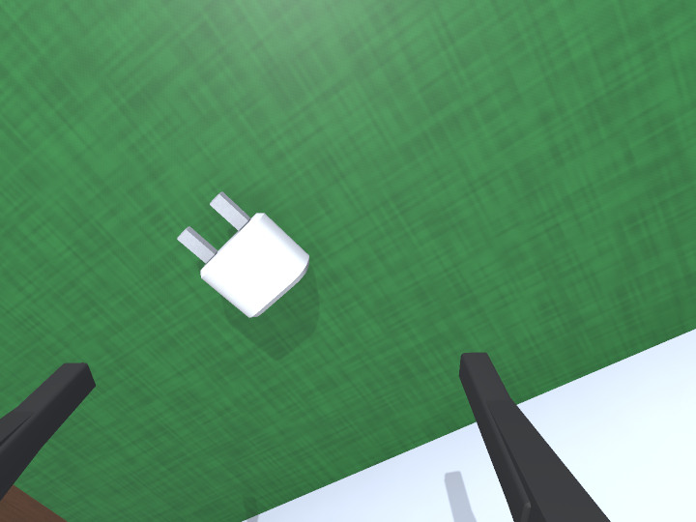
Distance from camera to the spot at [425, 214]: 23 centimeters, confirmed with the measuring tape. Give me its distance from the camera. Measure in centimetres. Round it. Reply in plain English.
The depth of the spot at [425, 214] is 23 centimeters.
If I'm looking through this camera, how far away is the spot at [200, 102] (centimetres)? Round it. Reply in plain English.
Measured from the camera, the spot at [200, 102] is 21 centimeters away.
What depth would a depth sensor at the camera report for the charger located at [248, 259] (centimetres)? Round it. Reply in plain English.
Along the camera's viewing axis, the charger located at [248, 259] is 21 centimeters out.
